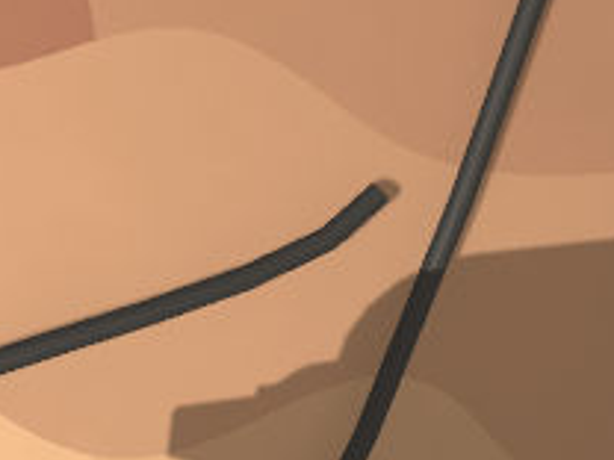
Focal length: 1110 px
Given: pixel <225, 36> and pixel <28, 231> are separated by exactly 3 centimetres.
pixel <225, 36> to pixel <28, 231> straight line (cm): 3
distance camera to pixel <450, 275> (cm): 14
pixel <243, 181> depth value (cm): 12
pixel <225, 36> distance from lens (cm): 12
